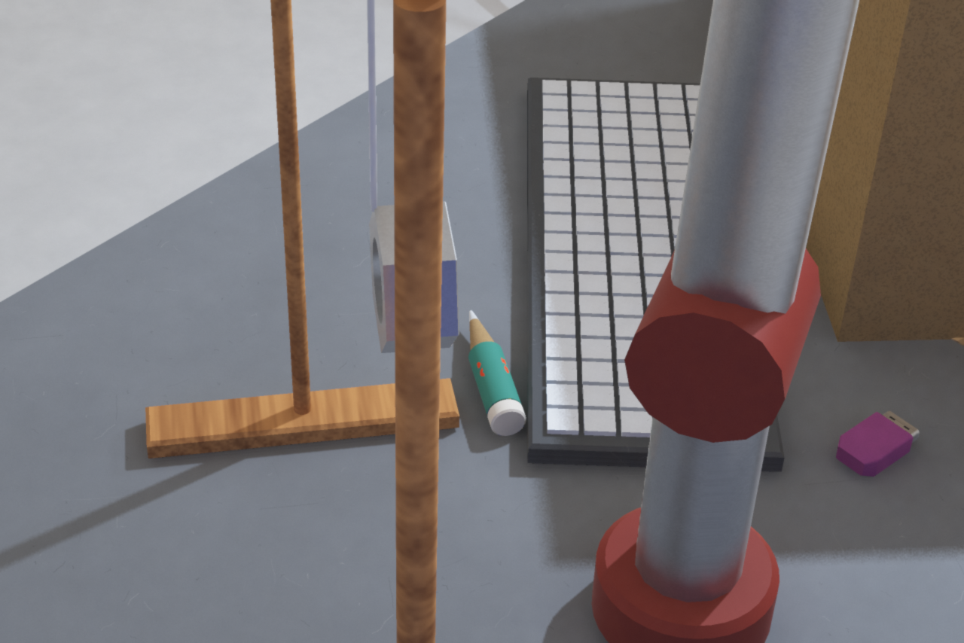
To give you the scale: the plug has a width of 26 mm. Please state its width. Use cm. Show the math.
Actual span ≈ 2.6 cm (given)
There's nothing to calculate: the width is 2.6 cm.
